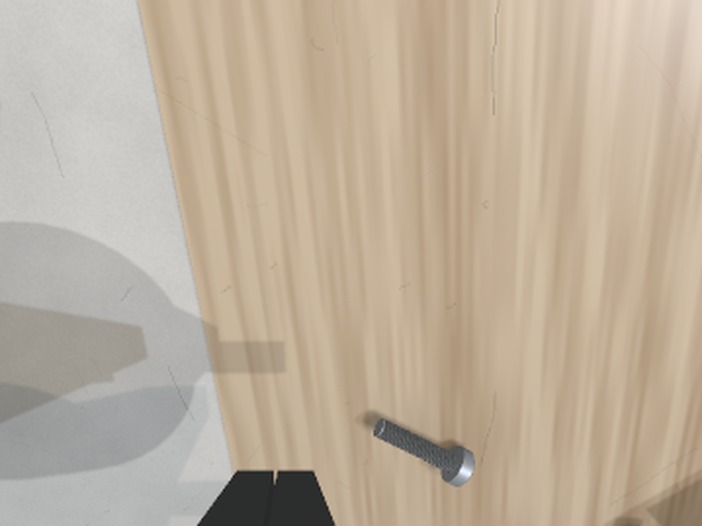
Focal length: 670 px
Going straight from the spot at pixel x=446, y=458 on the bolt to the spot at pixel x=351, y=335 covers 4.7 cm.
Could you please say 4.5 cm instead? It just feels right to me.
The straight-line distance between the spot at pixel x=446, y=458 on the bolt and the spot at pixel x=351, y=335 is 4.7 cm.
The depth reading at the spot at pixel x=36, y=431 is 20.1 cm.
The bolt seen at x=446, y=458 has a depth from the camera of 19.6 cm.
